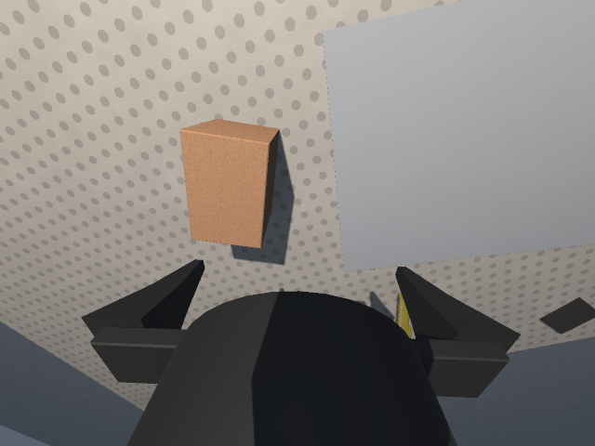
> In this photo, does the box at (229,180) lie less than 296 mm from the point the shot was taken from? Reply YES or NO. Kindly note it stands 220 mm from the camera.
YES
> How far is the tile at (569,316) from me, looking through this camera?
It's 440 mm away.
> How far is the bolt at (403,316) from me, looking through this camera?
Depth: 421 mm.
